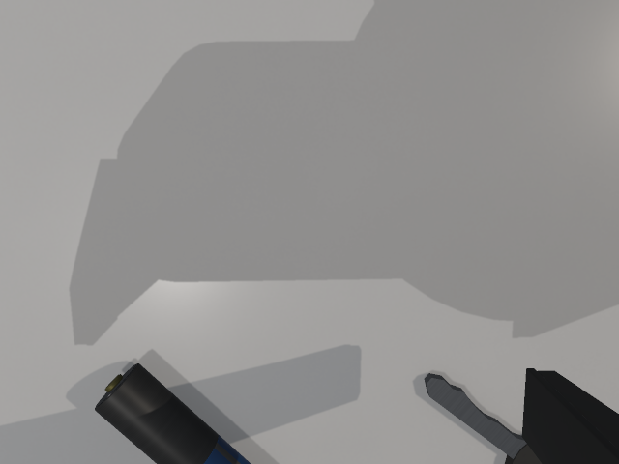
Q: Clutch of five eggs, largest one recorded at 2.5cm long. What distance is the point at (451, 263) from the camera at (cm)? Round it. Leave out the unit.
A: 13
